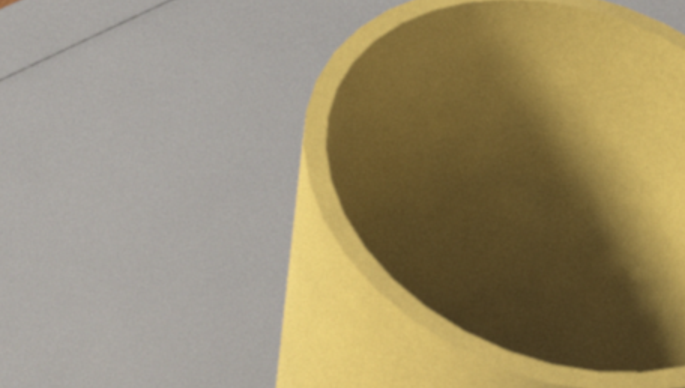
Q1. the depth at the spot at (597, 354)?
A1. 13.9 inches.

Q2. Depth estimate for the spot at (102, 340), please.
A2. 15.4 inches.

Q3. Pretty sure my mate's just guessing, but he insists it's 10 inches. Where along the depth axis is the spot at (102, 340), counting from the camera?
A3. 15.4 inches.

